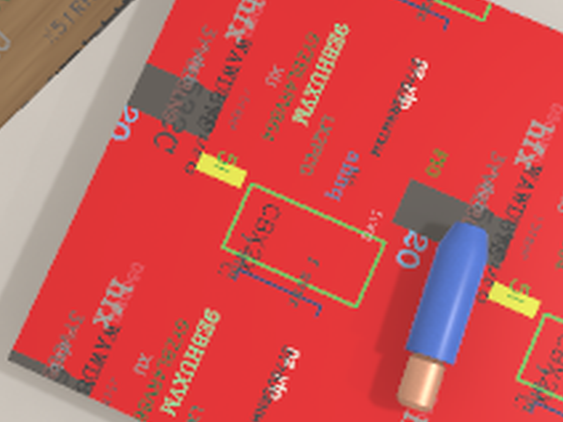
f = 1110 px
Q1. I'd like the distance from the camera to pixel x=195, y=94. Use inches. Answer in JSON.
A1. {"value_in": 12}

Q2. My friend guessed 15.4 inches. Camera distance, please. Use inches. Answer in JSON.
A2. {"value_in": 12}

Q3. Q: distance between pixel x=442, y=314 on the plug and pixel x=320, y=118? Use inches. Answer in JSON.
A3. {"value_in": 2.5}

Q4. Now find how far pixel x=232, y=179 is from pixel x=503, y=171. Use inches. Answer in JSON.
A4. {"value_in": 2.9}

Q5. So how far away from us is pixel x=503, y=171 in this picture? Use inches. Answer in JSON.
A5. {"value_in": 11.9}

